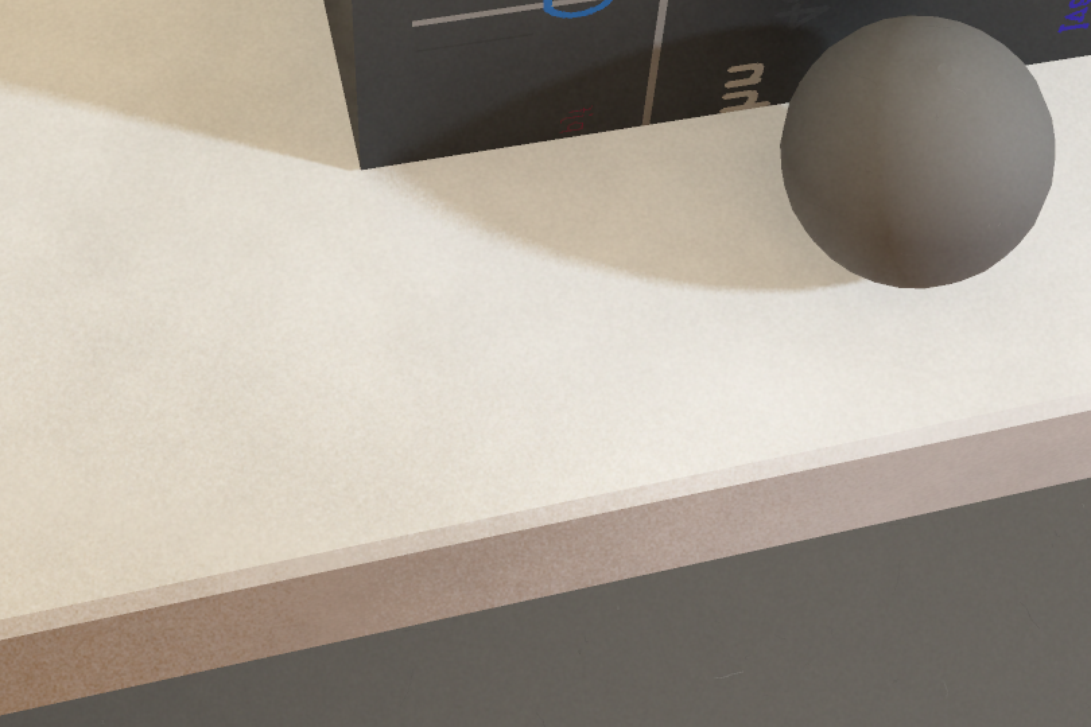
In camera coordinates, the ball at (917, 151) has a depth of 0.283 m.
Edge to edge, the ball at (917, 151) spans 0.038 m.
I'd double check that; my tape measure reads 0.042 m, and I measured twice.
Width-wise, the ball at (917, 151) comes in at 0.042 m.
